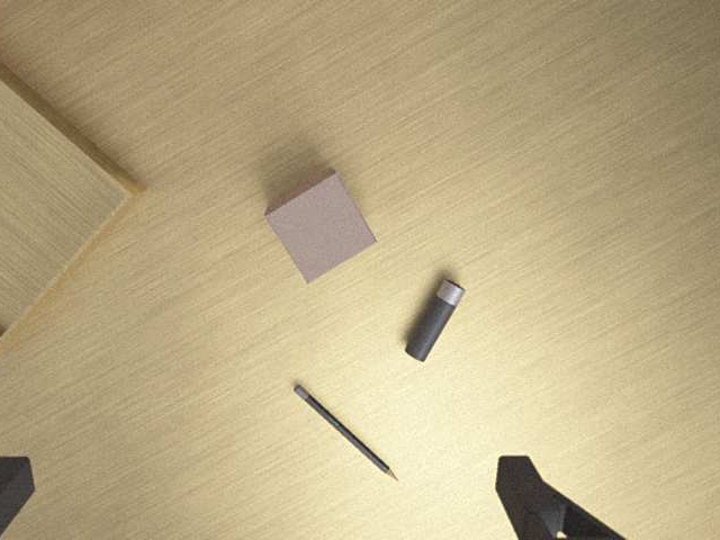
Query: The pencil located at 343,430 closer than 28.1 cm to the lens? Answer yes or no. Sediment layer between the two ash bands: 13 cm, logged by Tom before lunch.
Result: No
